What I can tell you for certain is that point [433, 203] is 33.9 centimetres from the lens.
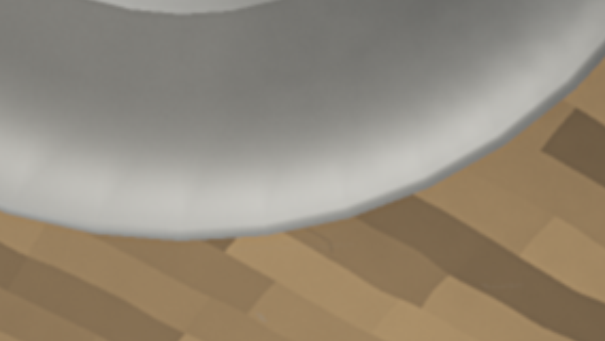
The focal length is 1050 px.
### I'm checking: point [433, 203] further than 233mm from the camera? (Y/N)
Y.

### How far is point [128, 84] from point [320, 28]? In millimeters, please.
58mm.

